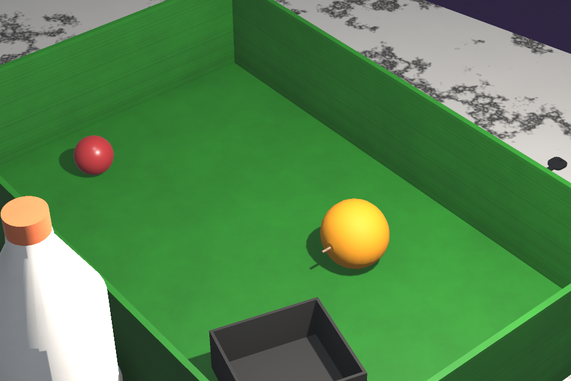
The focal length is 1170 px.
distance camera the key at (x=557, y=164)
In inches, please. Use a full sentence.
The depth at the key at (x=557, y=164) is 50.1 in.
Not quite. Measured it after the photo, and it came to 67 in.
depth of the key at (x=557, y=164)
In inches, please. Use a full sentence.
The distance from the camera to the key at (x=557, y=164) is 67 in.
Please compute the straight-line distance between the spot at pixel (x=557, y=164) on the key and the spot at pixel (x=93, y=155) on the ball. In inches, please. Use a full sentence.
Between the spot at pixel (x=557, y=164) on the key and the spot at pixel (x=93, y=155) on the ball, the distance is 26.4 in.
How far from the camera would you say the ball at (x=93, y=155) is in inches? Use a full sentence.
The z-distance from the camera to the ball at (x=93, y=155) is 64.9 in.
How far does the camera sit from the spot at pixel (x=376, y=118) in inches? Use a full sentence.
In camera coordinates, the spot at pixel (x=376, y=118) has a depth of 65.6 in.
